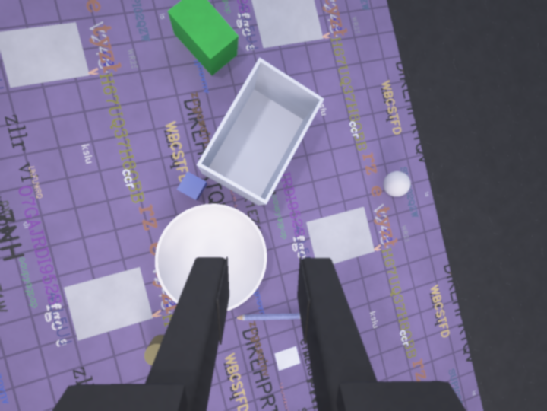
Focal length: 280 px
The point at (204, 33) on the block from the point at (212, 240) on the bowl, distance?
I get 28.2 cm.
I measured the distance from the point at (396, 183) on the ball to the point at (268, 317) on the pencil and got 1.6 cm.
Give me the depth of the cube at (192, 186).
39.1 cm or so.
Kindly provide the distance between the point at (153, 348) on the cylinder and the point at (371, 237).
roughly 35.8 cm
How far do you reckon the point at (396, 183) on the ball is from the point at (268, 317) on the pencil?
About 27.9 cm, going by the photo. Is 1.6 cm a typo?
